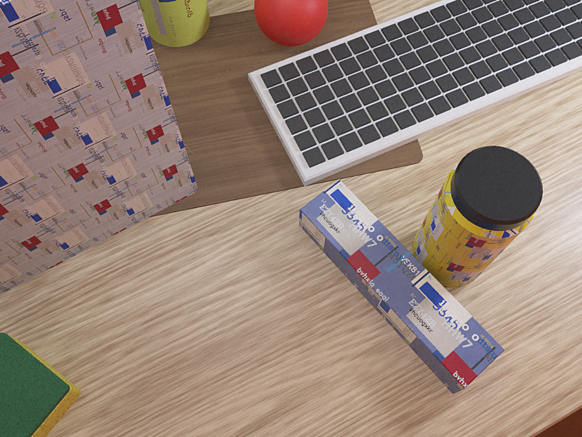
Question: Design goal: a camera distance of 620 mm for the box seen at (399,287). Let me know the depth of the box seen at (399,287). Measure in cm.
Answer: The box seen at (399,287) sits about 48.2 centimeters away.

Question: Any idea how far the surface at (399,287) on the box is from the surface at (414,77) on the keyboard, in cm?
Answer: That's roughly 21.9 centimeters.

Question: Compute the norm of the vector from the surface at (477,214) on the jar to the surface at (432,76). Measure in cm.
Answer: It's about 23.7 centimeters.

